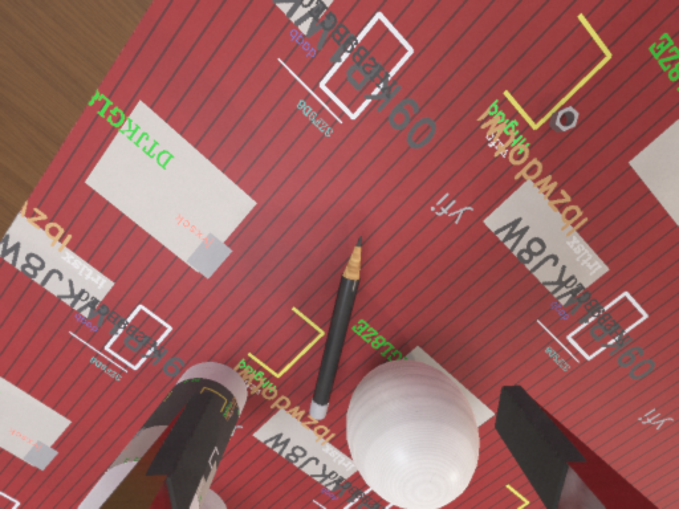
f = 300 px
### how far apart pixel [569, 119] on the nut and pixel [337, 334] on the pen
Straight line: 160mm.

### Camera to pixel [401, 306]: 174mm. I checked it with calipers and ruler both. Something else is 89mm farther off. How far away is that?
That comes to 263mm.

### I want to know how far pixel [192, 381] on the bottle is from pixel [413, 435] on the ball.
123mm

